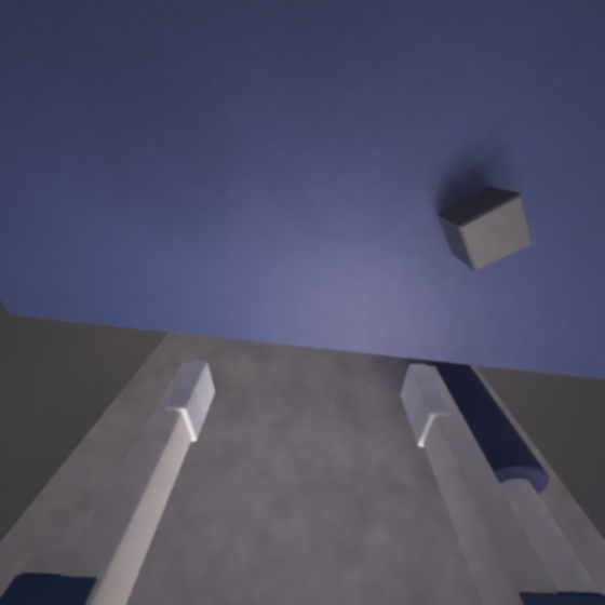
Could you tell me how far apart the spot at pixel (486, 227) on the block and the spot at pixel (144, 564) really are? 47.3 centimetres
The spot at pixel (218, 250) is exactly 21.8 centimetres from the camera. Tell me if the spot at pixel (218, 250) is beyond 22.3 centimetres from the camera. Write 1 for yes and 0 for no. 0
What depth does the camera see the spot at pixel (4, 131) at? 18.1 centimetres
